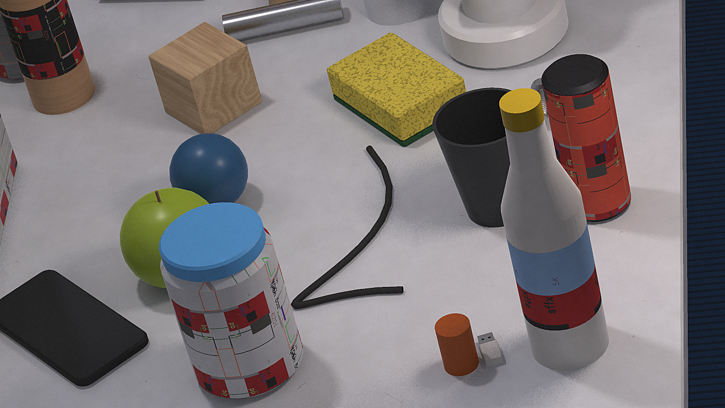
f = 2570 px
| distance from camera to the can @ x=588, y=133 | 2.02 metres |
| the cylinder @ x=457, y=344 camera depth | 1.94 metres |
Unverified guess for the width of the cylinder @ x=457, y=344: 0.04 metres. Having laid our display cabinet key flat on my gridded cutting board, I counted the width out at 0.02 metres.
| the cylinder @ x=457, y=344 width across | 0.03 metres |
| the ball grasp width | 0.07 metres |
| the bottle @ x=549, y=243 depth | 1.87 metres |
